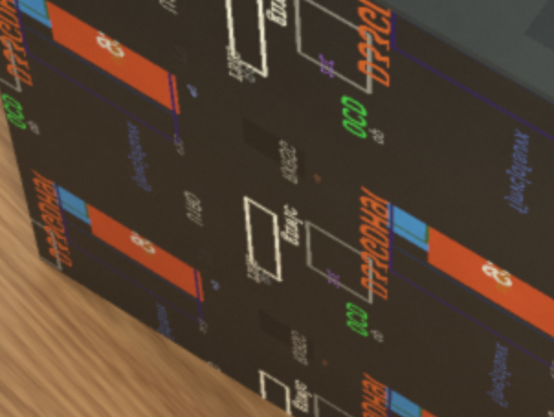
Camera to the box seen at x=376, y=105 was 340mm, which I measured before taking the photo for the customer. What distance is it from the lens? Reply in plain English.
It's 340mm, as stated.

